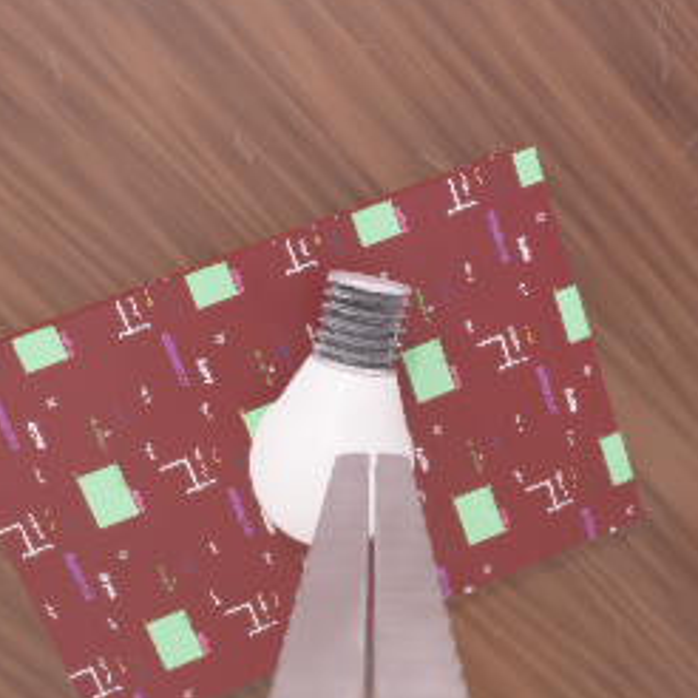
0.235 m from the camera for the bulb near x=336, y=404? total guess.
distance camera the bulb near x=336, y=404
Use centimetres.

19.3

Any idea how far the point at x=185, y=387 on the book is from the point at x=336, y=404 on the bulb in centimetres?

6.1

